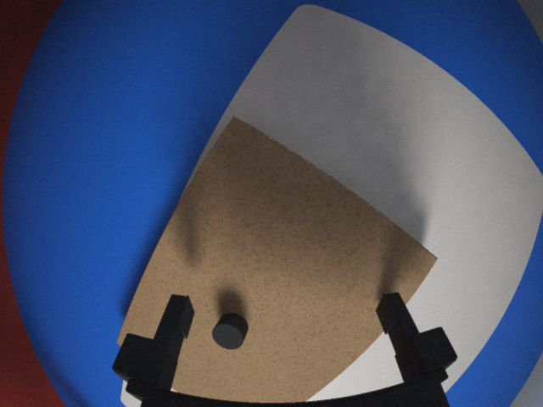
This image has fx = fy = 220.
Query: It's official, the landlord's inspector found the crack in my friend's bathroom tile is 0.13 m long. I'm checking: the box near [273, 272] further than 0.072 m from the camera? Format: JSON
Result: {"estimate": true}
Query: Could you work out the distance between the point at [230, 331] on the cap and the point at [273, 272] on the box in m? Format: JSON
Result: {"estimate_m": 0.04}
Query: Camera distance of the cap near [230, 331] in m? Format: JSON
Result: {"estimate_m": 0.101}
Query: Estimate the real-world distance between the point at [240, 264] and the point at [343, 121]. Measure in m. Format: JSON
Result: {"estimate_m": 0.103}
